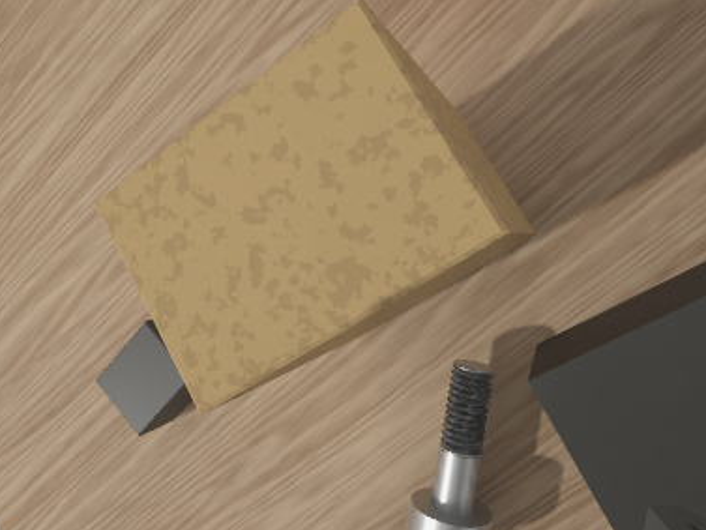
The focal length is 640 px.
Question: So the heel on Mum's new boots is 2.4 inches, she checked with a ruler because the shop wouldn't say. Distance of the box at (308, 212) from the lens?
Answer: Around 4.1 inches.

